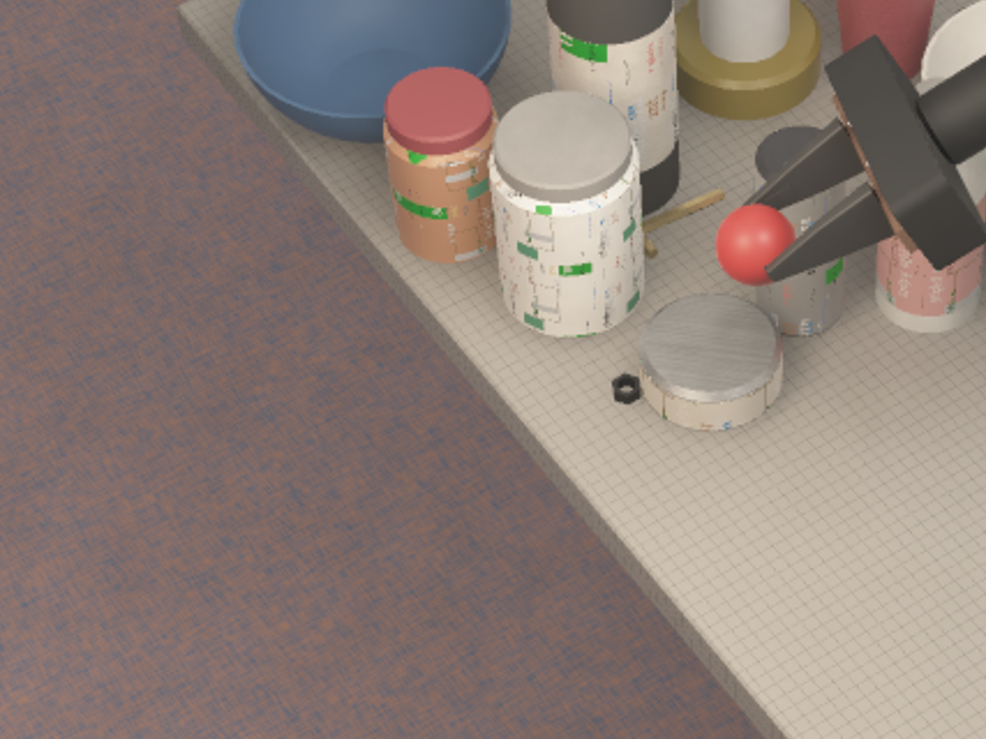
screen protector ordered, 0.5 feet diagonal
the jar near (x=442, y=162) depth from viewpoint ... 5.9 feet.
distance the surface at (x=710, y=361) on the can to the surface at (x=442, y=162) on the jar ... 0.7 feet.
